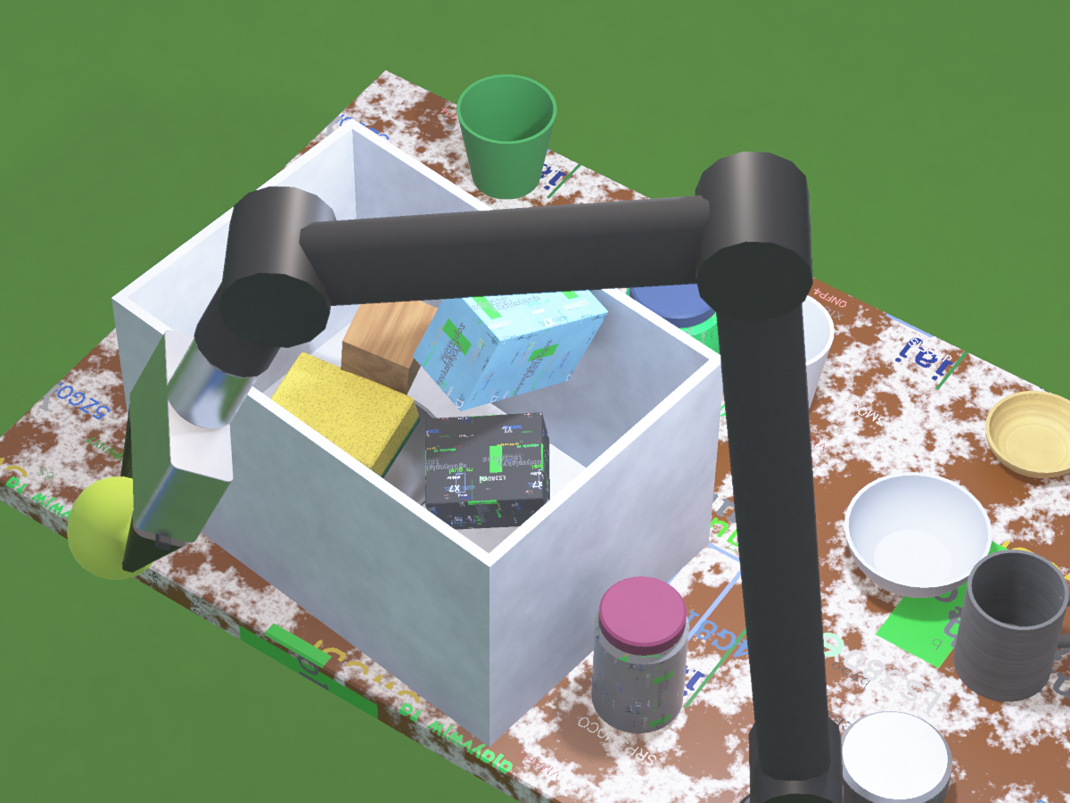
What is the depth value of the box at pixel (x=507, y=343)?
2.21 m
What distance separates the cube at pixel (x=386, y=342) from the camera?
2.36 m
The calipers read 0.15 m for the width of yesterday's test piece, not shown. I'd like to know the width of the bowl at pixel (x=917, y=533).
0.11 m
